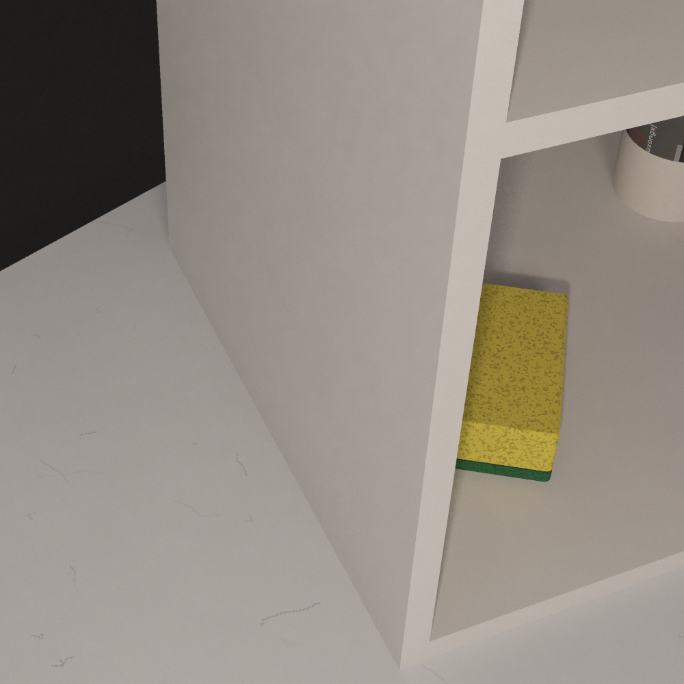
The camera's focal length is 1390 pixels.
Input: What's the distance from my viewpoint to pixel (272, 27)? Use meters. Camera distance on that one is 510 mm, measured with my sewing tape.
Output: 0.51 m
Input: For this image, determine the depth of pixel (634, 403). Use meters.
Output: 0.663 m
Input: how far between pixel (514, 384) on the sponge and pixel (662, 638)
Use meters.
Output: 0.127 m
